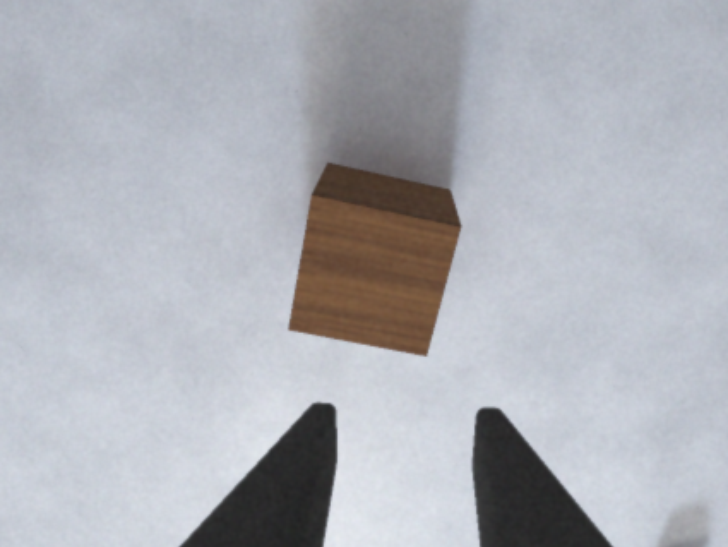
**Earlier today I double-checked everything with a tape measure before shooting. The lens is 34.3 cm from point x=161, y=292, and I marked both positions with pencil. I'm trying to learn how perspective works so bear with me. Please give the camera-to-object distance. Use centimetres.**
According to the information above, 34.3 cm.

